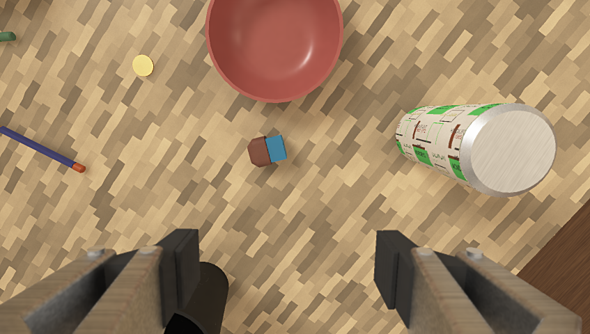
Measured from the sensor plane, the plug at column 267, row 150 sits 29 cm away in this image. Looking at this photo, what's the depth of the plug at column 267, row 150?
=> 29 cm
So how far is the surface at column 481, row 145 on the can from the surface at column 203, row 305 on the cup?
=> About 23.3 cm
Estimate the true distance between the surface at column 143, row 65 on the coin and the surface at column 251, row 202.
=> About 16.6 cm
